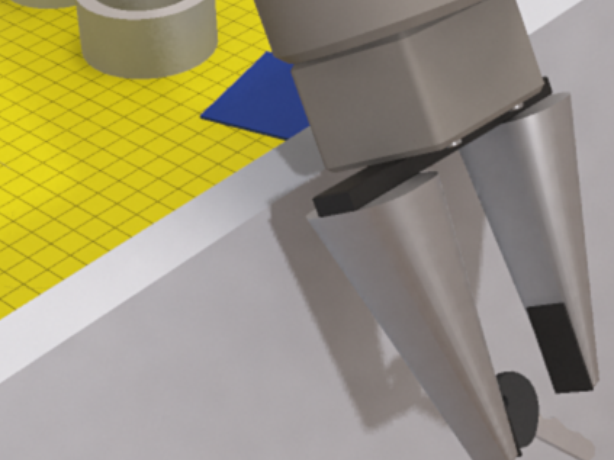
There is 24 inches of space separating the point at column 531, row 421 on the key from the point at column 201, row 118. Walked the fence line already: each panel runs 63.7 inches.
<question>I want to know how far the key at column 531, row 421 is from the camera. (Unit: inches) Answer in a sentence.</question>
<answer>The range from the camera to the key at column 531, row 421 is 17.8 inches.</answer>
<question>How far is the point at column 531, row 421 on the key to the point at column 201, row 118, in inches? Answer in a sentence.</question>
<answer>The point at column 531, row 421 on the key and the point at column 201, row 118 are 24 inches apart.</answer>
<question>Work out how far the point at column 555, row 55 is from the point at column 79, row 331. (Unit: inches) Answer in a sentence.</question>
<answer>Going straight from the point at column 555, row 55 to the point at column 79, row 331 covers 8.8 inches.</answer>
